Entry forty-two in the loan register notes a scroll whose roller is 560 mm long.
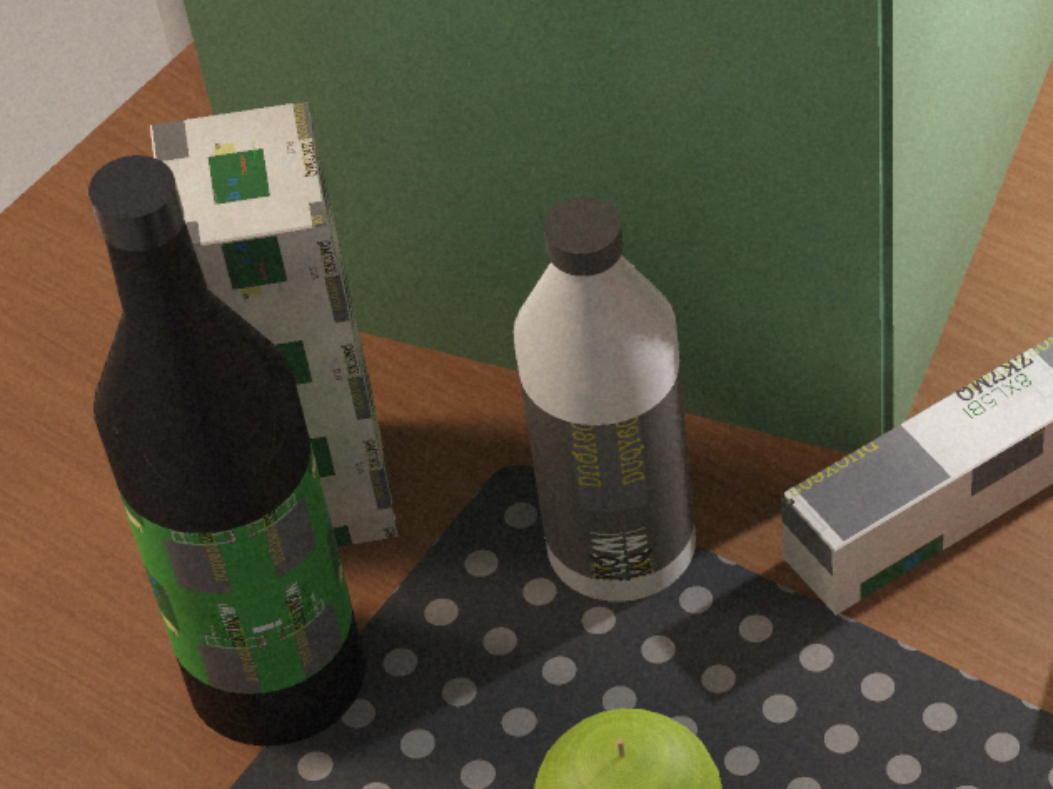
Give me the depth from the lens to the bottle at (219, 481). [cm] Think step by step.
Real span: about 7.5 cm
Opposite edges: (115, 480), (305, 417)
Span in pixels = sqrt((305 - 115)^2 + (480 - 417)^2) = 200 px
Focal length: about 3050 px
Distance = focal length * real span / span in pixels = 3050 * 7.5 / 200 = 114.4 cm
